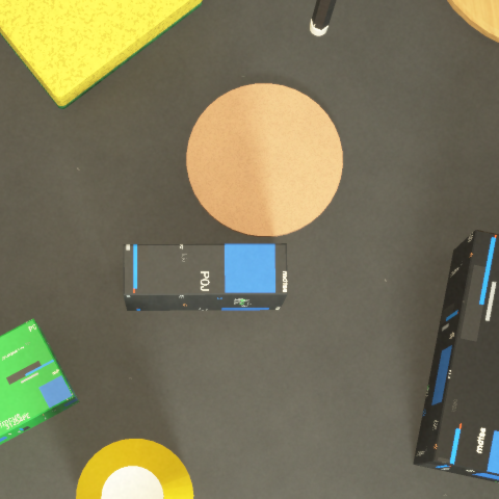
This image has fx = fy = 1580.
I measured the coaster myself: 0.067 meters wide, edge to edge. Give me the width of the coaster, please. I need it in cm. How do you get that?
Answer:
Actual size = 6.7 cm, as given
There's nothing to calculate: the width is 6.7 cm.
